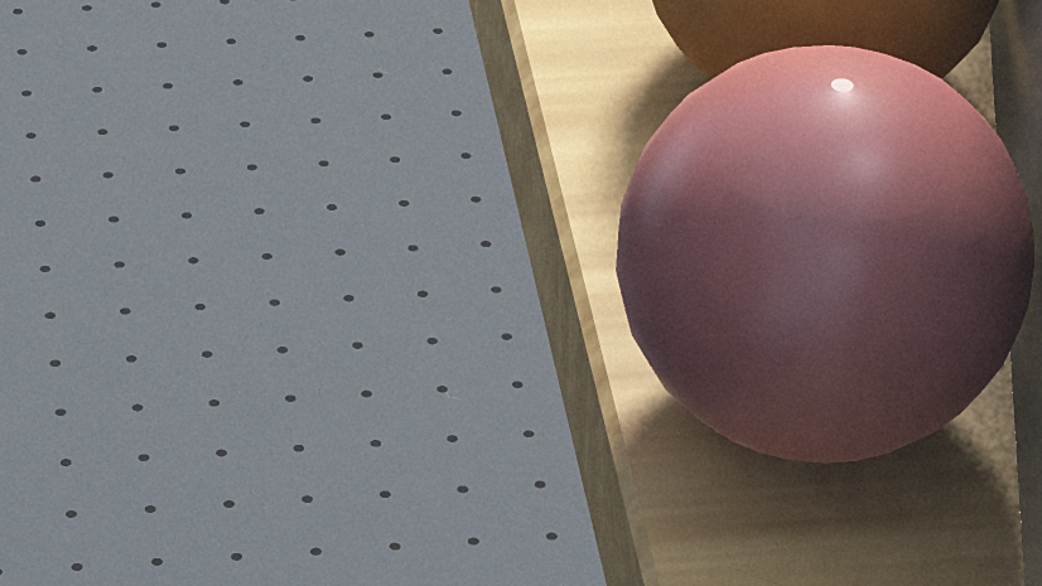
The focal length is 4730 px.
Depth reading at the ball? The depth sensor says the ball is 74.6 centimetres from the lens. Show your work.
Distance from the camera = 74.6 cm (your figure)
Answer: 74.6 cm
